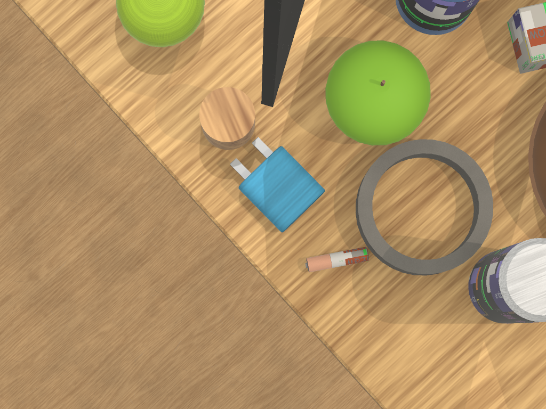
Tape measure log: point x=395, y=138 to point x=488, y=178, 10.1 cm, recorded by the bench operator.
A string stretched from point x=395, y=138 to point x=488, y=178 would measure 10.1 cm.
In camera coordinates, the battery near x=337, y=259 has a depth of 115.2 cm.
